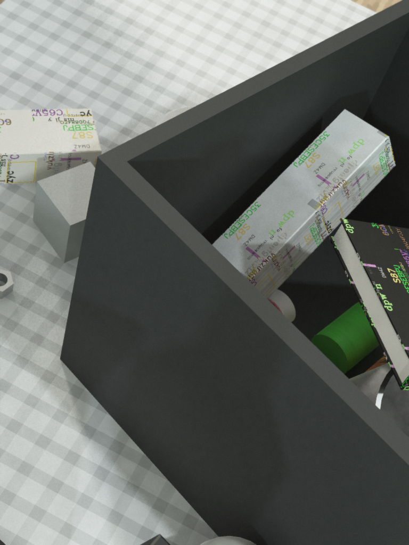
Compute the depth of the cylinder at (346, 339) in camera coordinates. Around 687 mm.
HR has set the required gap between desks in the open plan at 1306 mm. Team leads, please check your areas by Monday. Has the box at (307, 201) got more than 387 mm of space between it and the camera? Yes
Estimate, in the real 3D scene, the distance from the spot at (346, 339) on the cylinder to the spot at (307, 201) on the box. Straight line: 125 mm.
